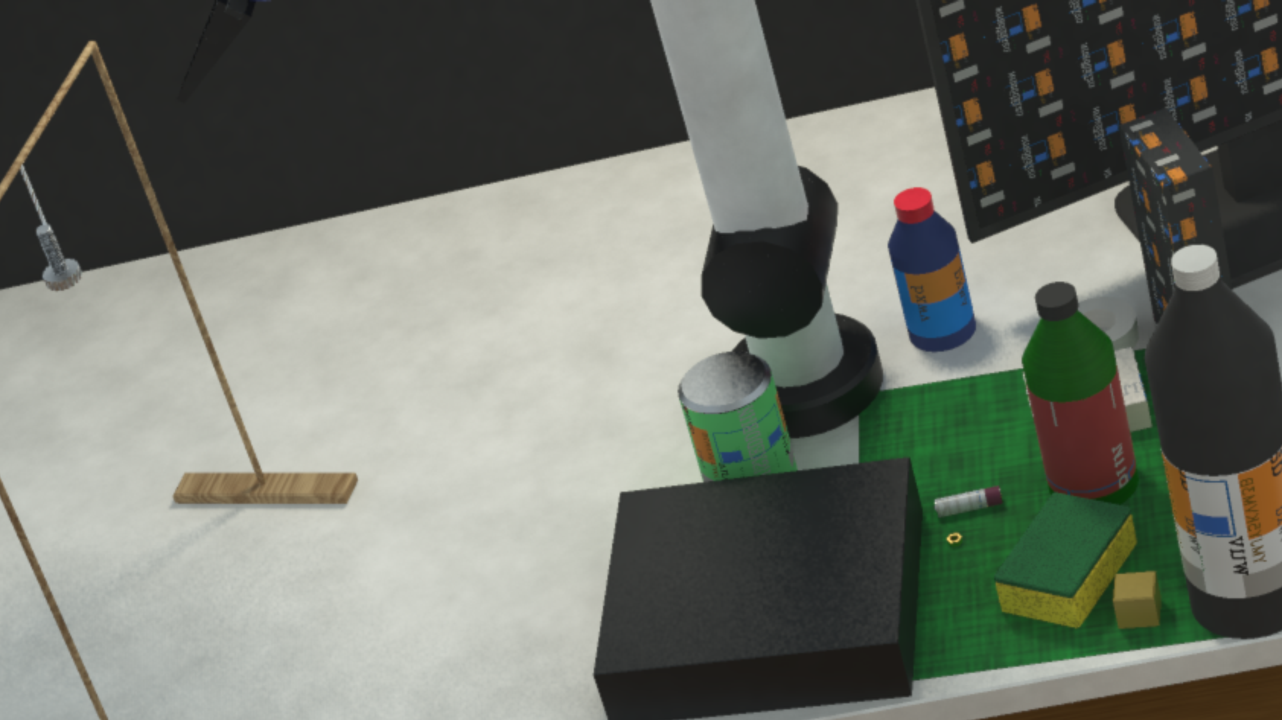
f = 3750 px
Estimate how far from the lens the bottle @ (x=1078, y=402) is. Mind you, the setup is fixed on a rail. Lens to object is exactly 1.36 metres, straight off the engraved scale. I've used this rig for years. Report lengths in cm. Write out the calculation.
Distance = 136.0 cm (given)
So the depth is 136.0 cm.
